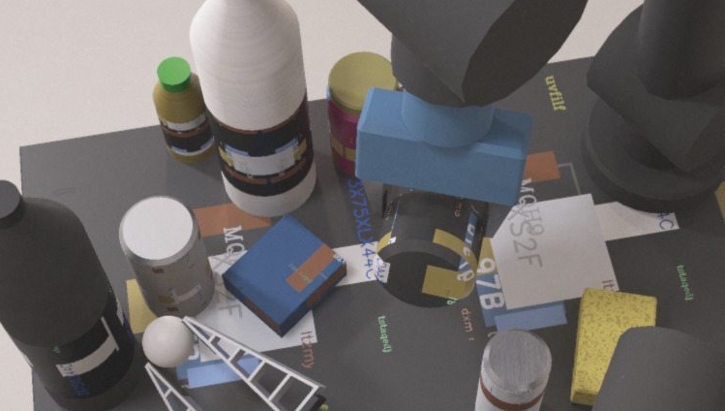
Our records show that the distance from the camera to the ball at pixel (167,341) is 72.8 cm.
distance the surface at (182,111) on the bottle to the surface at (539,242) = 25.9 cm
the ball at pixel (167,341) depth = 72.8 cm
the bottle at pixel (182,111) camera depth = 86.8 cm
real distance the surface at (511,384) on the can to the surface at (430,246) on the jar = 10.8 cm
